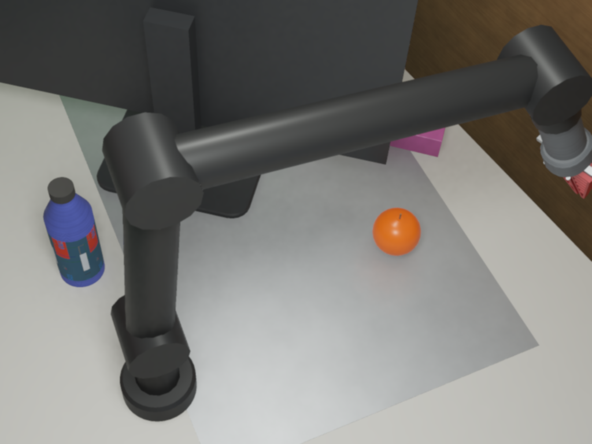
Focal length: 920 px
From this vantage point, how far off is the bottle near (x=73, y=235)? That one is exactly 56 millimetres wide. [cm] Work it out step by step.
True size: about 5.6 cm (from the question)
Opposite edges: (49, 237), (95, 226)
Size in the image = sqrt((95 - 49)^2 + (237 - 226)^2) = 47 px
Depth = focal length * true size / size in the image = 920 * 5.6 / 47 = 109.6 cm
